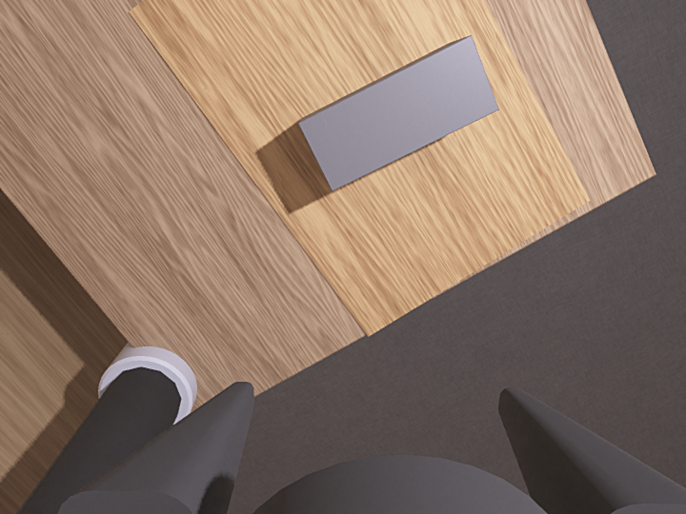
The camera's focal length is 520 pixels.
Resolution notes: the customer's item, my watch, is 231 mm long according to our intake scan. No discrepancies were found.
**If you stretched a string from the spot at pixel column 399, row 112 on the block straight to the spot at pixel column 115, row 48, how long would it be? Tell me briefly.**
Somewhere around 239 mm.

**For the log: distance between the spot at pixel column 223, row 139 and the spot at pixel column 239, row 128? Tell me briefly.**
~17 mm

